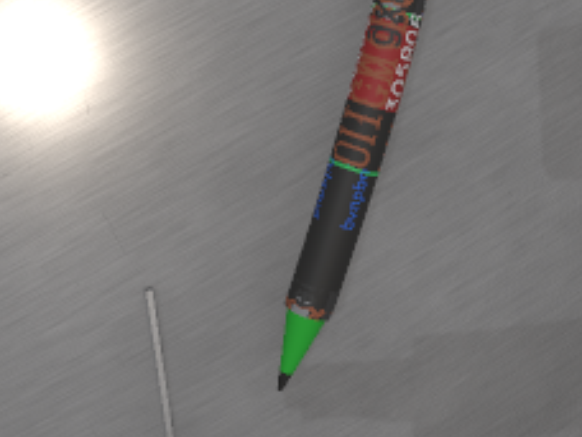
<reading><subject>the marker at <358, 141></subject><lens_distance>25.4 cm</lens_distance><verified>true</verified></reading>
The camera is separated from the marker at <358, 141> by 25.4 cm.
